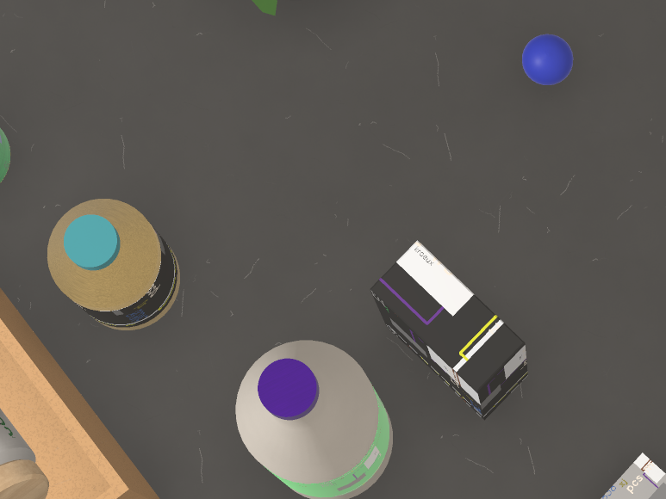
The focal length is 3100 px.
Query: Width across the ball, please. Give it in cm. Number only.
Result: 3
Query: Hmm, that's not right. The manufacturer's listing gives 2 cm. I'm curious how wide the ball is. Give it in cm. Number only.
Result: 2
